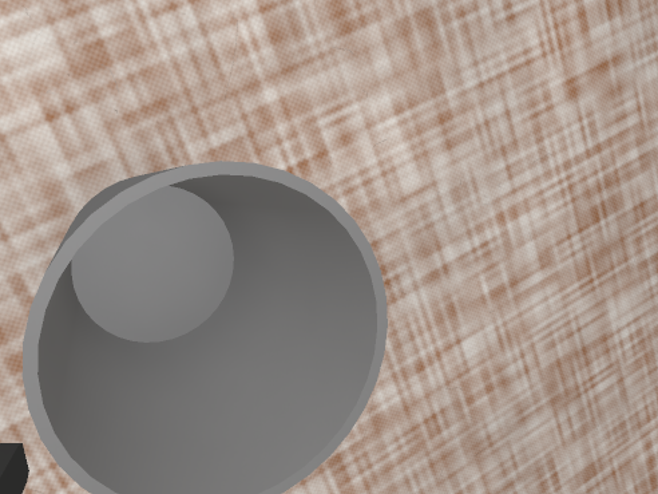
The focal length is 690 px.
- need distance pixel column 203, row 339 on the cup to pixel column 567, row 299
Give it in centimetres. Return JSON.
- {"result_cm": 17.4}
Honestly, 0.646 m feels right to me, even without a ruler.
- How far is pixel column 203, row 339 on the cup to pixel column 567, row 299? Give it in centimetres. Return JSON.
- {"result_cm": 17.4}
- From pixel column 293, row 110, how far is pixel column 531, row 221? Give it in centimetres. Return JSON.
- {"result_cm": 12.1}
